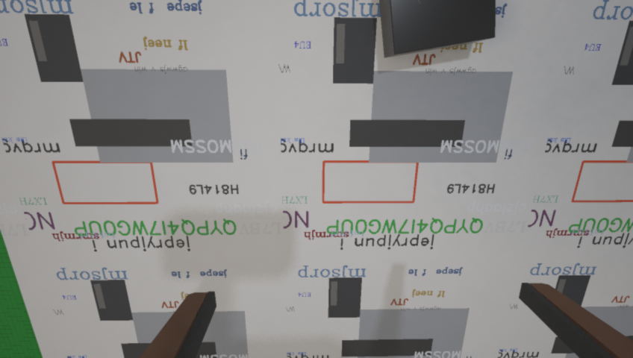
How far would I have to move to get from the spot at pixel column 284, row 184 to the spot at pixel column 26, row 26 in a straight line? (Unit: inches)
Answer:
7 inches
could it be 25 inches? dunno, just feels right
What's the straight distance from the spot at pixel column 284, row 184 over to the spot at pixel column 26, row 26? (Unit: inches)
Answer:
7 inches
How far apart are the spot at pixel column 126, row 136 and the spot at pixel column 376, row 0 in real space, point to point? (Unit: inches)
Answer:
7 inches
